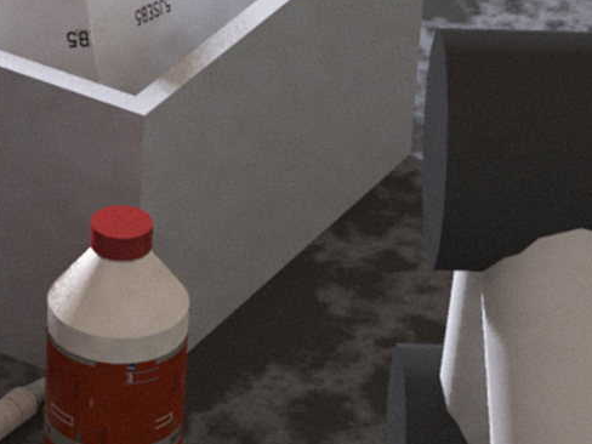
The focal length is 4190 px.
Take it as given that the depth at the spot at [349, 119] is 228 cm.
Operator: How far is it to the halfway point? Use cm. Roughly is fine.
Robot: 114 cm.
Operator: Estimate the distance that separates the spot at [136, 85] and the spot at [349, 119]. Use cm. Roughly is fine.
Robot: Roughly 16 cm.
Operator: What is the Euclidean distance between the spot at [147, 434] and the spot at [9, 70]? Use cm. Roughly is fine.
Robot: Roughly 20 cm.
